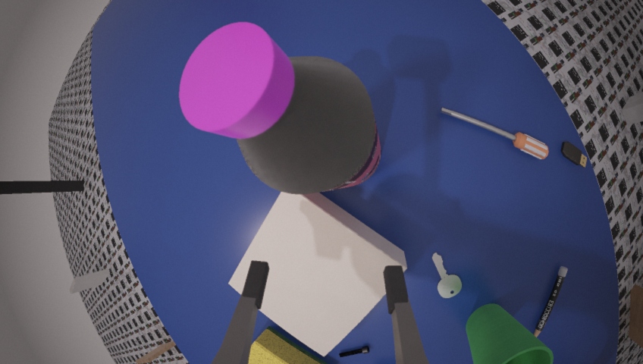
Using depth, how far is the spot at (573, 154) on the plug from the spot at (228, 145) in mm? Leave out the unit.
396
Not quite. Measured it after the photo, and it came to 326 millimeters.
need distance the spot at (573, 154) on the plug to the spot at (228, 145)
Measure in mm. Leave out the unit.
326
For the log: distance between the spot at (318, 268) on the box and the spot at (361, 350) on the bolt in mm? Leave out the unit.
106
